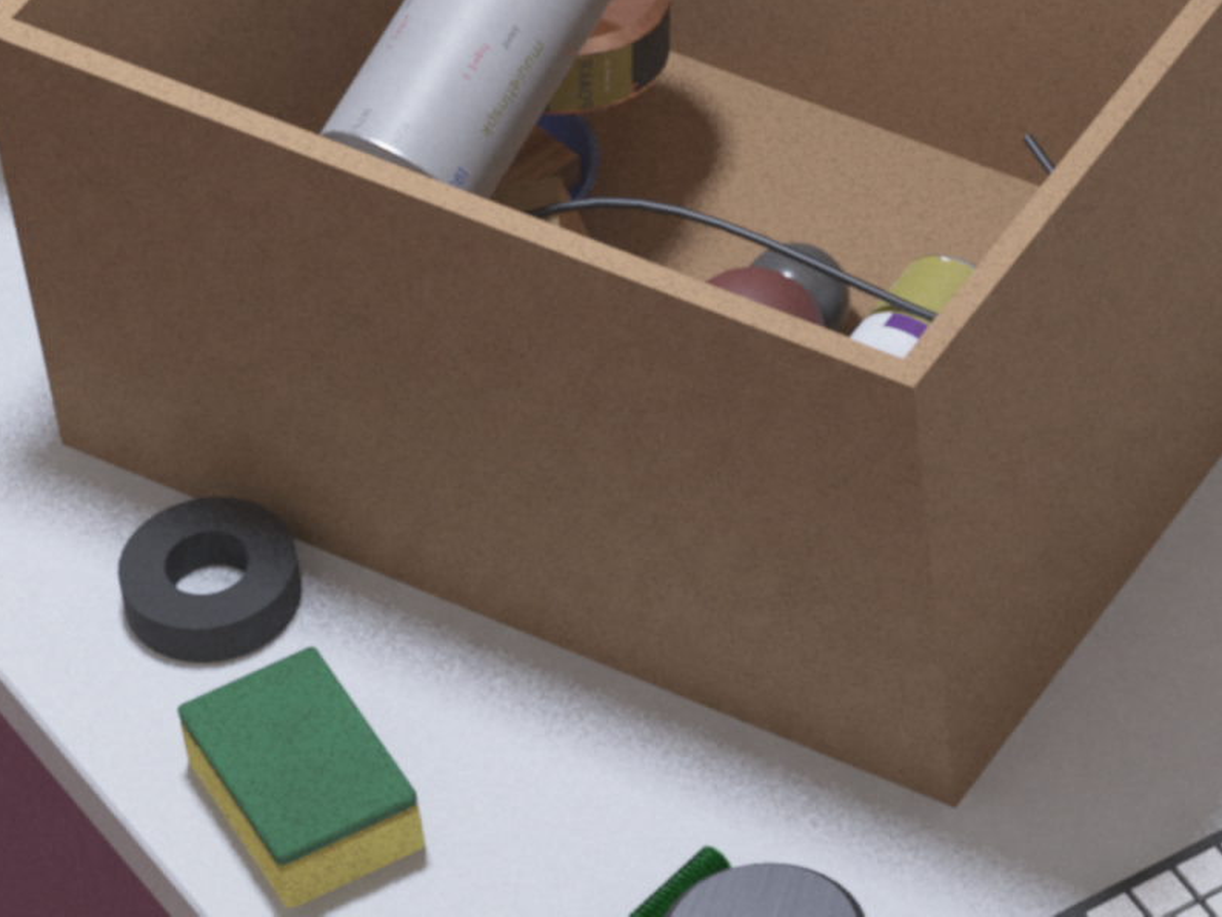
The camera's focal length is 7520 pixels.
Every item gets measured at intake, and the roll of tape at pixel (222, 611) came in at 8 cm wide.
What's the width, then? 8 cm.
